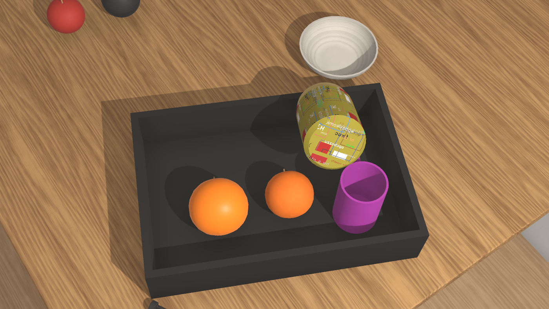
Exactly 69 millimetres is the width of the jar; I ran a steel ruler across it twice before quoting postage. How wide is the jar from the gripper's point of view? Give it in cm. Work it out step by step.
Real size ≈ 6.9 cm, as given
No estimate is needed, so the answer is 6.9 cm.
